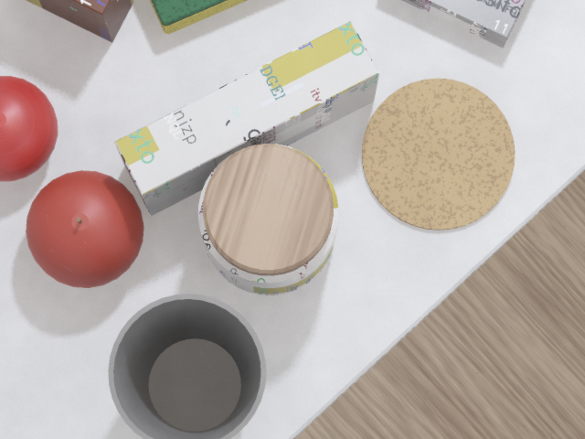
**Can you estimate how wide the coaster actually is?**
0.09 m.

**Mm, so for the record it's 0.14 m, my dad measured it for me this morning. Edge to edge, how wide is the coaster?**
0.14 m.

